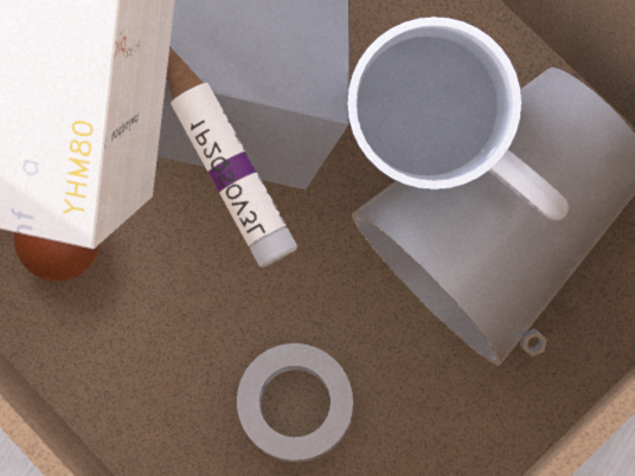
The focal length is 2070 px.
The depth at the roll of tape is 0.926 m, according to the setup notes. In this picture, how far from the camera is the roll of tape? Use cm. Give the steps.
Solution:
Depth = 92.6 cm (your figure)
Answer: 92.6 cm
